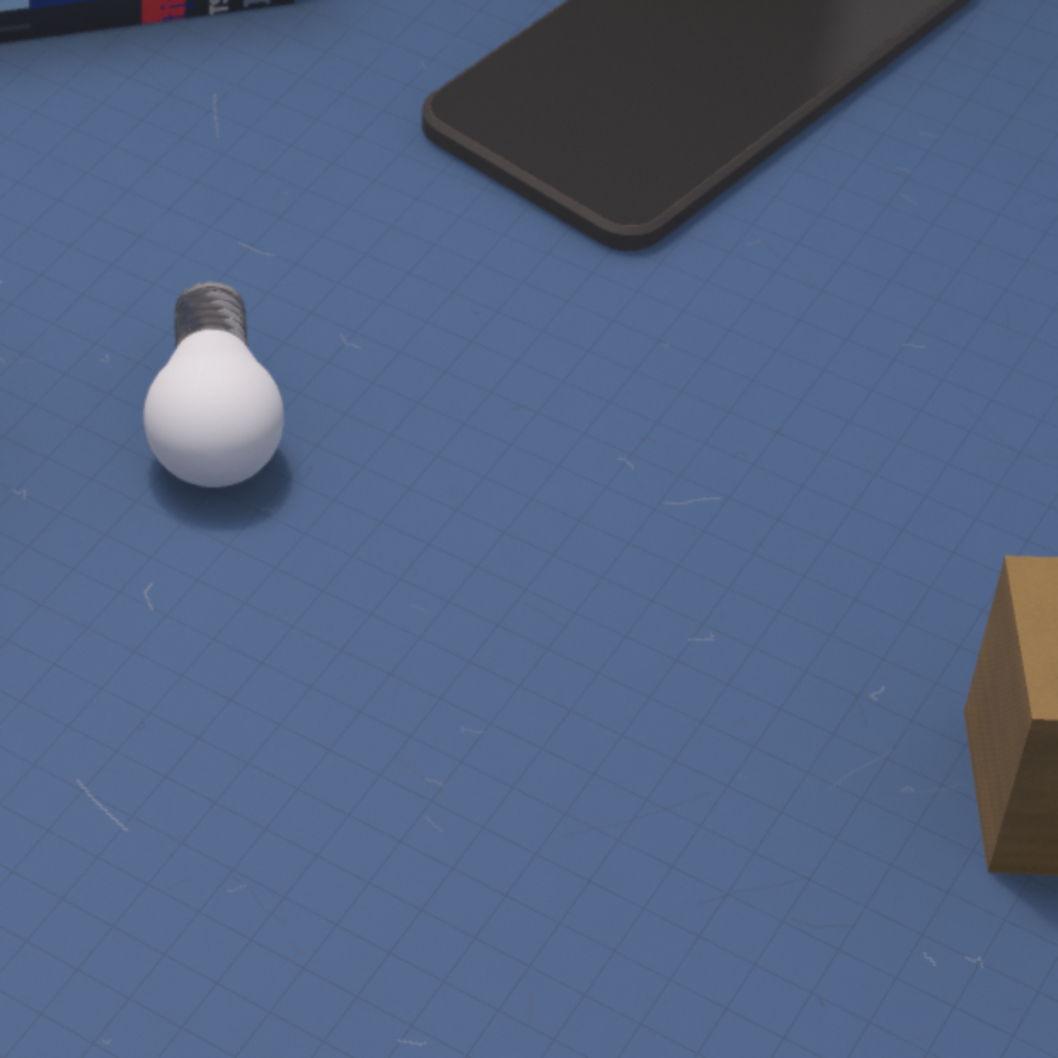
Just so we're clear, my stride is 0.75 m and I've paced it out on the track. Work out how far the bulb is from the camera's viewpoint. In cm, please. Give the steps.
Physical span ≈ 2.8 cm
Endpoints: (162, 369), (281, 406)
Span in the image = √((281 - 162)² + (406 - 369)²) = 125 px
Focal length ≈ 3130 px
Distance = focal length · physical span / span in the image = 3130 · 2.8 / 125 = 70.1 cm
